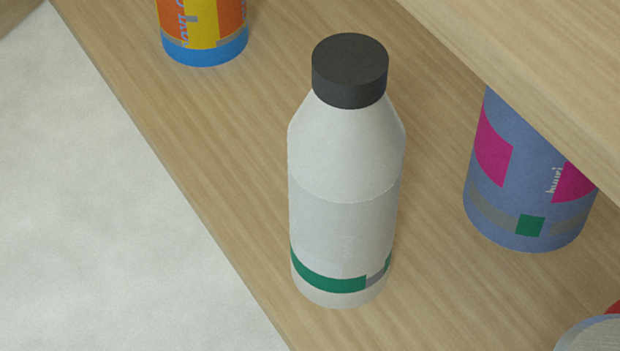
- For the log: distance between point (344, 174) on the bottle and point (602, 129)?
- Approx. 0.196 metres
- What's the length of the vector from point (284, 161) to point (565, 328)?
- Approx. 0.175 metres
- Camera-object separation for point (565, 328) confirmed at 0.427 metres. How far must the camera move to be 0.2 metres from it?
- 0.227 metres
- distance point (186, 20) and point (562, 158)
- Approx. 0.239 metres
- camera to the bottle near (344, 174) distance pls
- Approx. 0.354 metres
